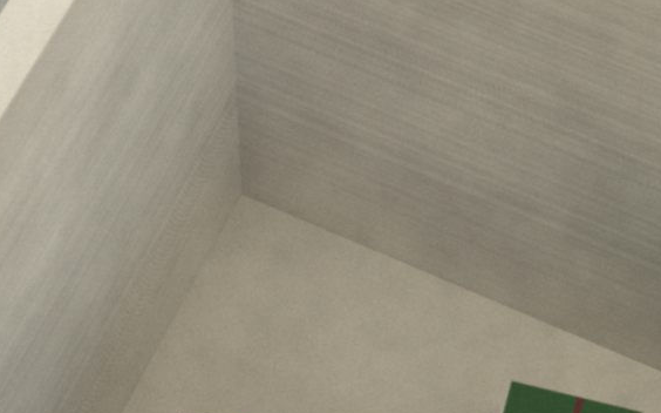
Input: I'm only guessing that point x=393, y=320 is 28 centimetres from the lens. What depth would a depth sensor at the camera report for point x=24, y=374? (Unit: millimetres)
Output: 504 mm.
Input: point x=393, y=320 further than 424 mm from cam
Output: Yep.
